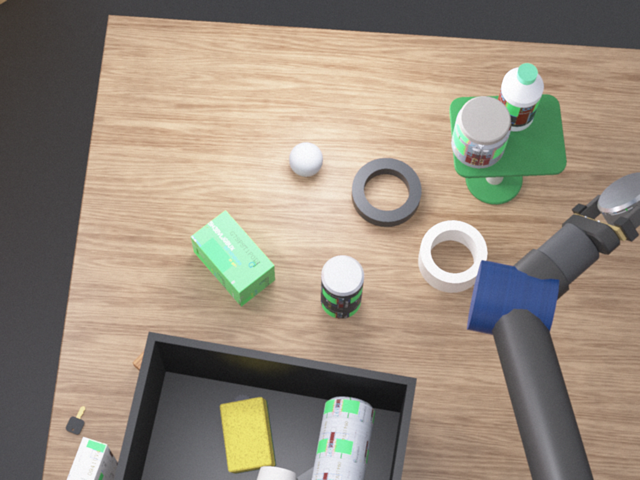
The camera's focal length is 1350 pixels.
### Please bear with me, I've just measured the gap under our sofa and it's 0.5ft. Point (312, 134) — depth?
7.6ft.

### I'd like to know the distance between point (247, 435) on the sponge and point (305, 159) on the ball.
1.5ft.

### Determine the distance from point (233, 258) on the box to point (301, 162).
0.7ft.

